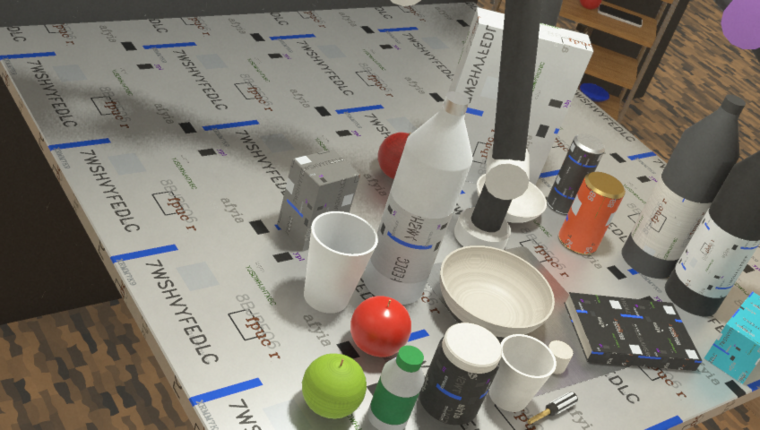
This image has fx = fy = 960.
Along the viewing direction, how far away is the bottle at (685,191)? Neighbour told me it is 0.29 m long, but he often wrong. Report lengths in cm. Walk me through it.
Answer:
Actual span ≈ 31.5 cm
Edges: (637, 270), (739, 97)
Span in pixels = √((739 − 637)² + (270 − 97)²) = 201 px
Depth = focal length × actual span / span in pixels = 960 × 31.5 / 201 = 150.4 cm
